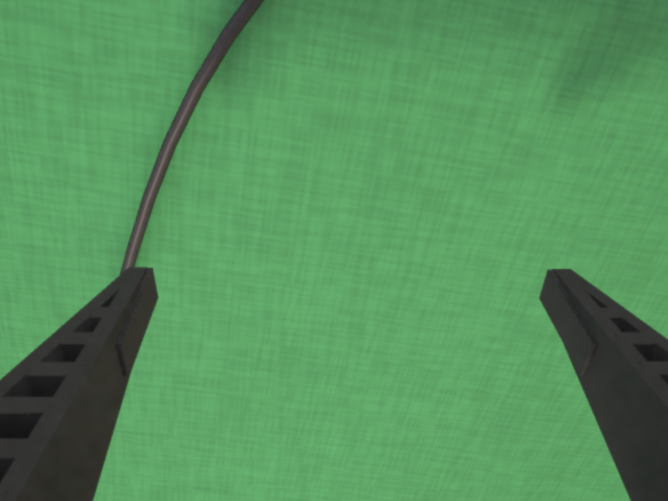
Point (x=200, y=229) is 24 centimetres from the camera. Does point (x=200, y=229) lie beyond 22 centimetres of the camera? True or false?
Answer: true
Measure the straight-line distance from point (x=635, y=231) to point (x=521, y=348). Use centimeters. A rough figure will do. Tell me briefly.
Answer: The Euclidean distance from point (x=635, y=231) to point (x=521, y=348) measures 8 centimetres.
